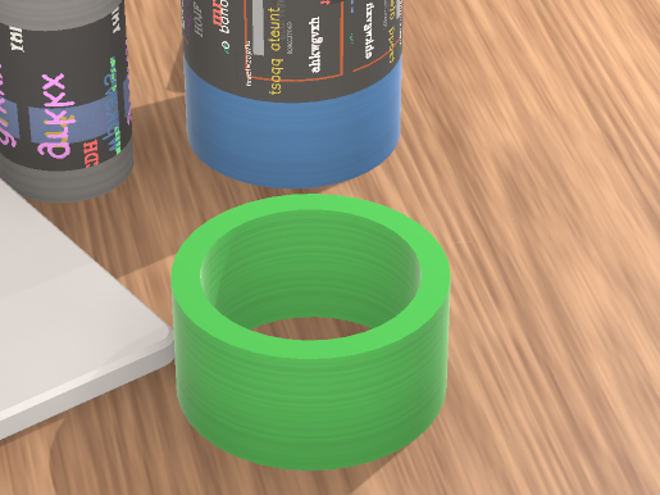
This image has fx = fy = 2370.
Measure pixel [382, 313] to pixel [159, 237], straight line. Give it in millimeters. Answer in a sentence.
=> I'd say 104 millimetres.
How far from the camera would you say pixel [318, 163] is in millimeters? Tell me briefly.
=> Roughly 933 millimetres.
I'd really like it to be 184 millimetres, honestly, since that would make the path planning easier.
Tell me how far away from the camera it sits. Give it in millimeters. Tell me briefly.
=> About 933 millimetres.
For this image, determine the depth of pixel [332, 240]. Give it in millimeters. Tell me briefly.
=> 850 millimetres, roughly.
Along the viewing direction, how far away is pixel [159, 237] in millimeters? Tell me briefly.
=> Close to 912 millimetres.
